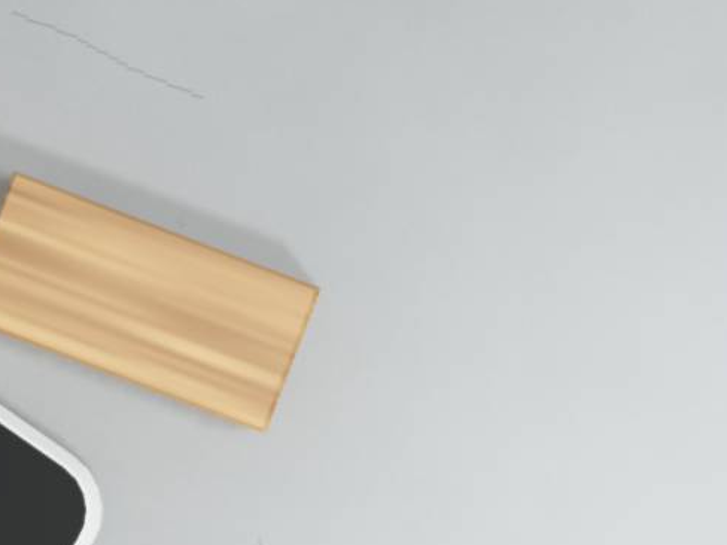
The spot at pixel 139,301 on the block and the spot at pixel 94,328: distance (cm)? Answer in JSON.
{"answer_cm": 0.7}
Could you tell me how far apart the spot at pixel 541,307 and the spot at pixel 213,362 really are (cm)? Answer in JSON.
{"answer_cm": 5.3}
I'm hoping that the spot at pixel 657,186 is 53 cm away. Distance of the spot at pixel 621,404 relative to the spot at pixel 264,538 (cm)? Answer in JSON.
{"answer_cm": 5.7}
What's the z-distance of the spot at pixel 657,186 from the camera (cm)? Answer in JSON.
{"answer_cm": 37.7}
